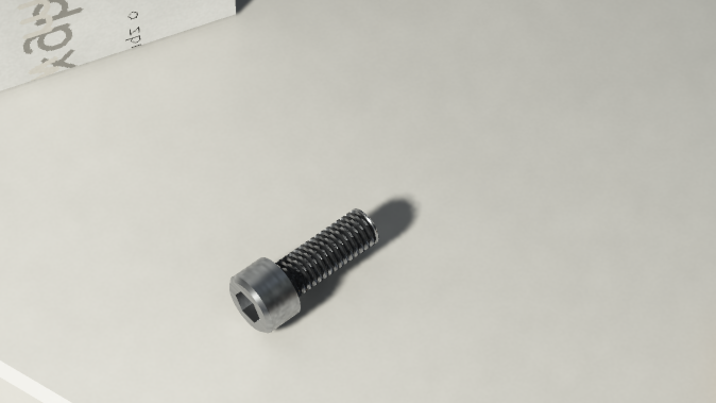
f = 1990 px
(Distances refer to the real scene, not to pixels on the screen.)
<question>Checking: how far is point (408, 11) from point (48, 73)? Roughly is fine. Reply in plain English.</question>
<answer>About 8 cm, straight-line.</answer>
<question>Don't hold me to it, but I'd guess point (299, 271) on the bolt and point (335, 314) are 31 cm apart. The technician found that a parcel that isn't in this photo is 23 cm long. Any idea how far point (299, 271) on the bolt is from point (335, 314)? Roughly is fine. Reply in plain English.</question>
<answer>roughly 1 cm</answer>
